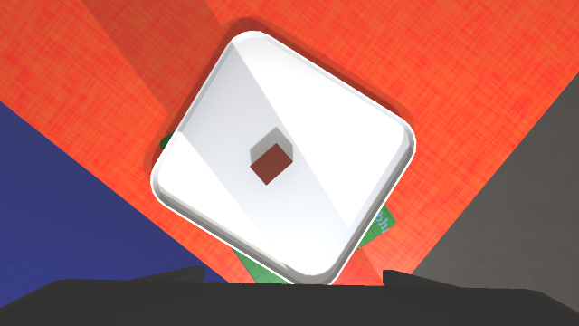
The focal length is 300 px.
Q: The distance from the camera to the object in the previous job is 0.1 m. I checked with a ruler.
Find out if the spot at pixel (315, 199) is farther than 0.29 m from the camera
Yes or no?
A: yes
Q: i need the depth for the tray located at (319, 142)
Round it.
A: 0.43 m
